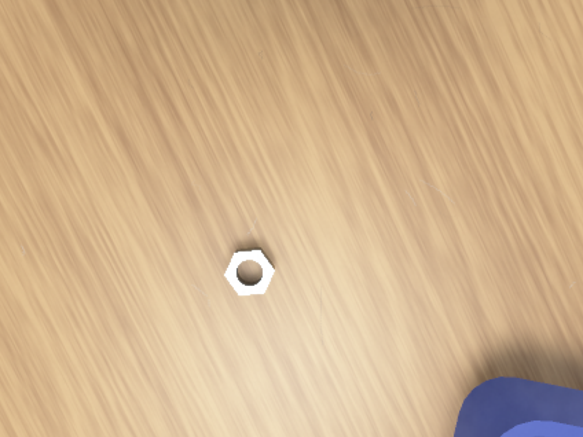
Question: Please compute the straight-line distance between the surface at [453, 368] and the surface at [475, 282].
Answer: 4.1 cm

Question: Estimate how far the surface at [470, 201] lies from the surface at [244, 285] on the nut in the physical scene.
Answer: 10.8 cm

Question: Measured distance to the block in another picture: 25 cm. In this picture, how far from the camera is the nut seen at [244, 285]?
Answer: 37.2 cm

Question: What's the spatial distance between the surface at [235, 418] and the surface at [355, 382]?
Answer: 5.8 cm

